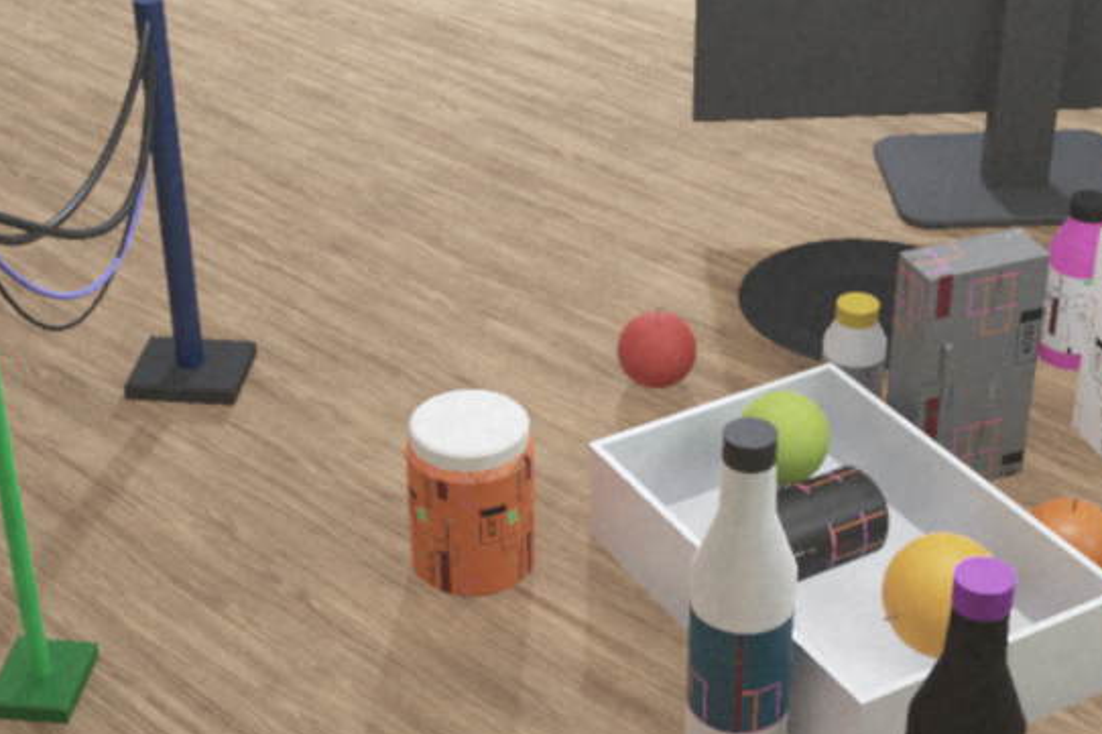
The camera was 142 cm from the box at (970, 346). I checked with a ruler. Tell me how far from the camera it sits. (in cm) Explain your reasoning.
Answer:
Depth = 142.0 cm (from the question)
So the depth is 142.0 cm.
